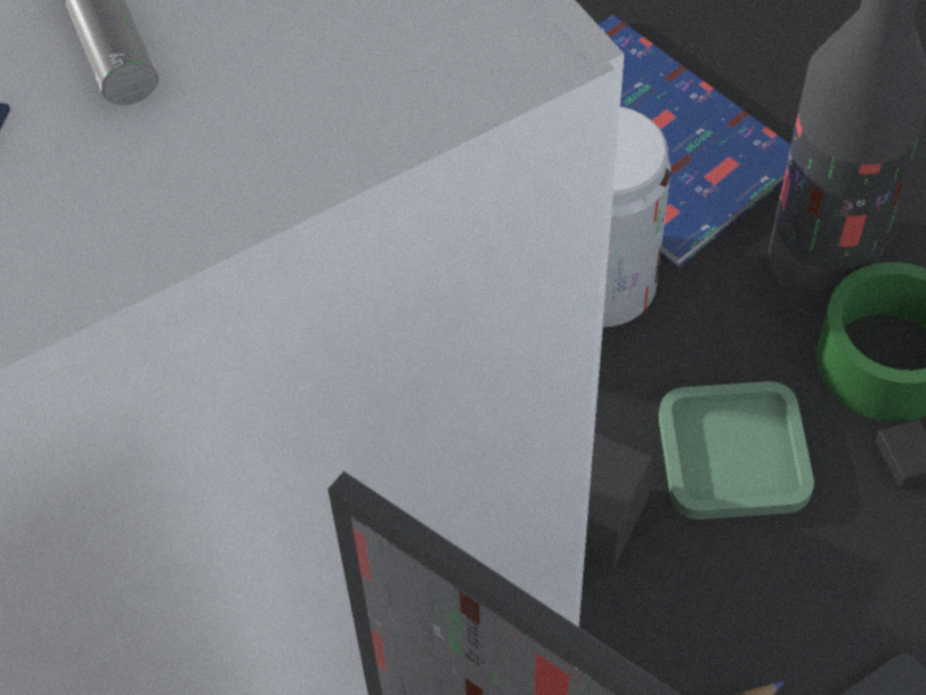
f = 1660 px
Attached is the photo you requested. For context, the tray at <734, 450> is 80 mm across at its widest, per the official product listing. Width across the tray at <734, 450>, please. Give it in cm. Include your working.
Real size ≈ 8.0 cm (as stated)
There's nothing to calculate: the width is 8.0 cm.
